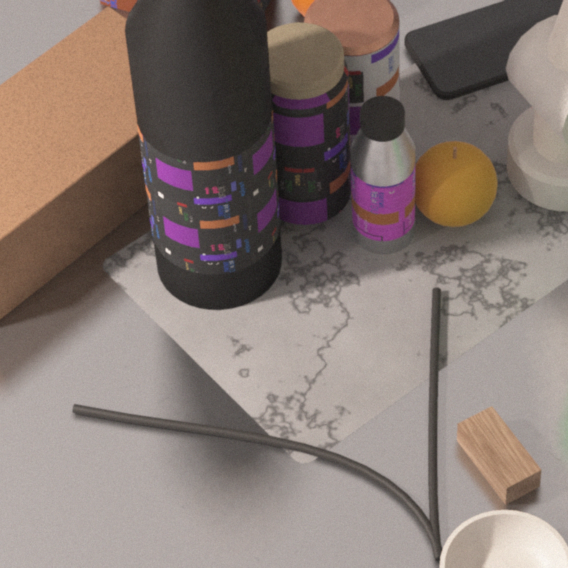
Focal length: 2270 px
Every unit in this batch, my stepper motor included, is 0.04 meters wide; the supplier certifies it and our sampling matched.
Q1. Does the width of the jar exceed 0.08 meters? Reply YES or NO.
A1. NO

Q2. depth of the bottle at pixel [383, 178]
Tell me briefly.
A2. Measured from the camera, the bottle at pixel [383, 178] is 1.53 meters away.

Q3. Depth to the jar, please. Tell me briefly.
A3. Relative to the camera, the jar sits at a depth of 1.52 meters.

